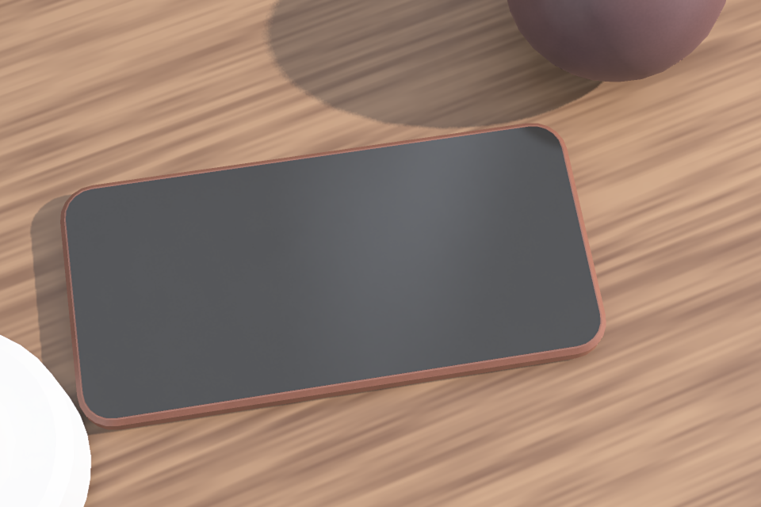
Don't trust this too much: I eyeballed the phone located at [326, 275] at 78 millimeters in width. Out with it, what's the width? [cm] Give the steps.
Depth ≈ 42.6 cm
Opposite edges: (309, 155), (347, 393)
Size in pixels = sqrt((347 - 309)^2 + (393 - 155)^2) = 241 px
Focal length ≈ 1400 px
Actual size = depth * size in pixels / focal length = 42.6 * 241 / 1400 = 7.3 cm
